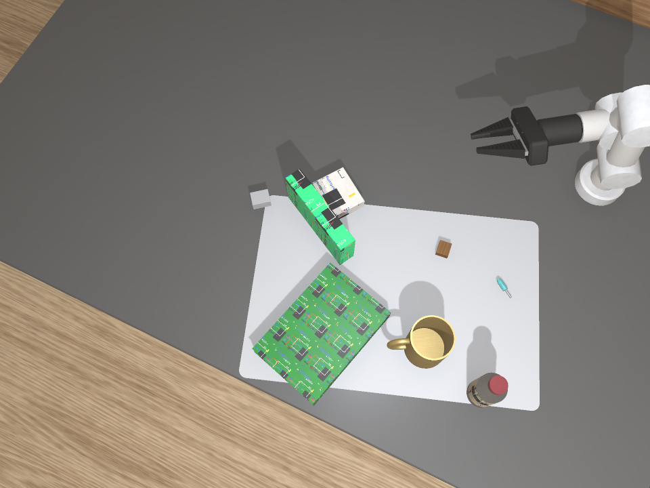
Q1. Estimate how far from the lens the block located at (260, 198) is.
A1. 1219 mm from the camera.

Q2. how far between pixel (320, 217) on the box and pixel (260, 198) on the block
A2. The distance is about 156 mm.

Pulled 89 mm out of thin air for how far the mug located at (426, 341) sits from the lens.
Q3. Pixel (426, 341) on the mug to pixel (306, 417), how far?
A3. roughly 771 mm

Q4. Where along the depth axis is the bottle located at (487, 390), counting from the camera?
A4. 1003 mm or so.

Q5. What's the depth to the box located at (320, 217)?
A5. Roughly 1130 mm from the viewpoint.

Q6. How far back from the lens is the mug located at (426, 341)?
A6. I'd estimate 1138 mm.

